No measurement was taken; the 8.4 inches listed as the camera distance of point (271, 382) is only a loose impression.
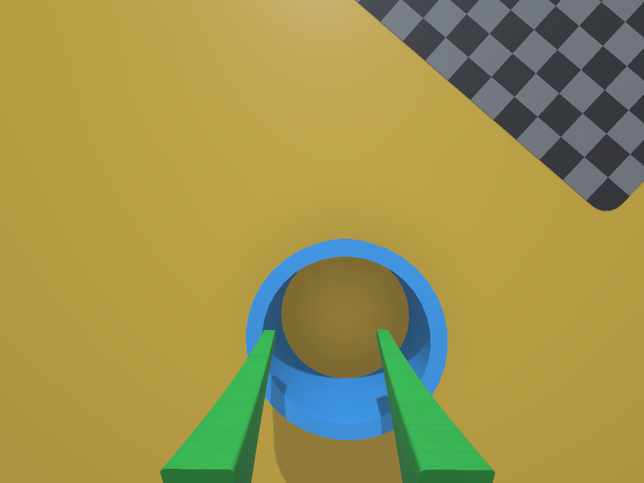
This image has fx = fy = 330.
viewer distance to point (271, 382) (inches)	6
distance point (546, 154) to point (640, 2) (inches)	3.8
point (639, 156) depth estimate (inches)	7.3
